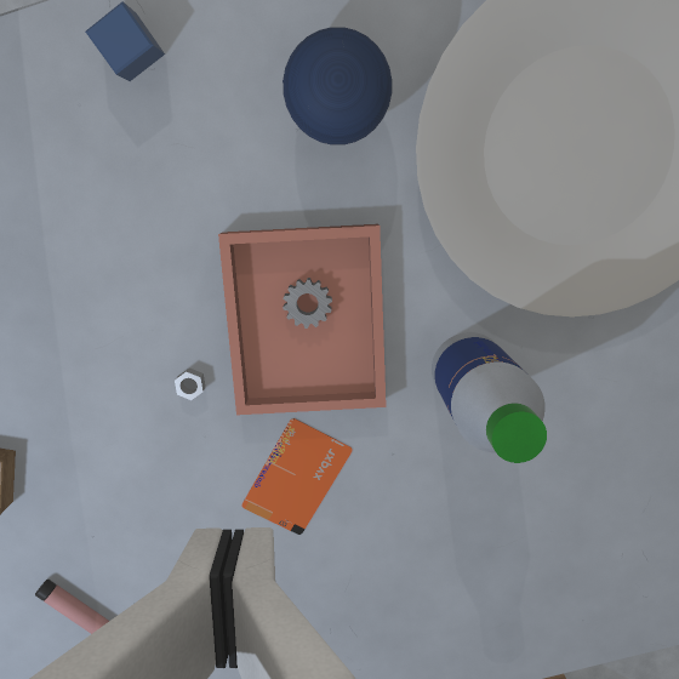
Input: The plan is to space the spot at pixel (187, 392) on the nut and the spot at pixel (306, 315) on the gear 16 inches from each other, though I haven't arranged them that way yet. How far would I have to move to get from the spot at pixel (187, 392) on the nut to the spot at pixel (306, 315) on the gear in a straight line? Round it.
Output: 4 inches
